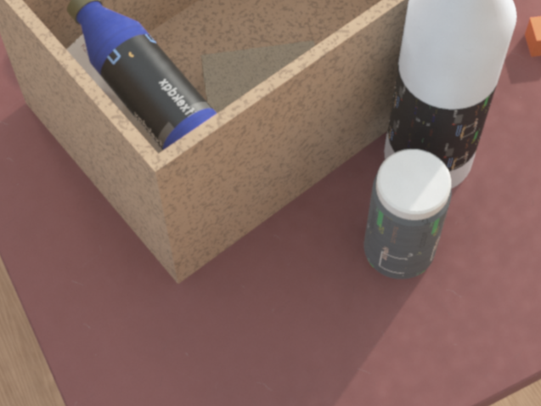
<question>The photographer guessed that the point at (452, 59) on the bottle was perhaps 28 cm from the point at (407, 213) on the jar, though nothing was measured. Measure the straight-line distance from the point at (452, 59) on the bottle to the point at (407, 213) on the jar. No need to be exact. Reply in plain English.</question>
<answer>Looks like 13 cm.</answer>
